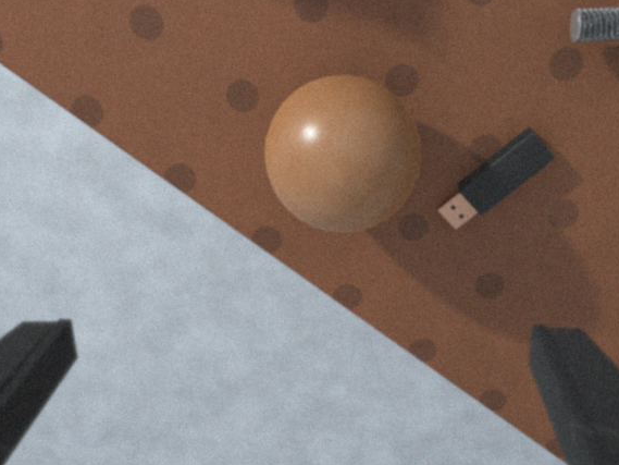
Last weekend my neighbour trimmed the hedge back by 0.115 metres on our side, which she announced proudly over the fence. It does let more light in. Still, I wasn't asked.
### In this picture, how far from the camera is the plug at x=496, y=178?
0.272 metres

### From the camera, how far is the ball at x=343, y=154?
0.225 metres

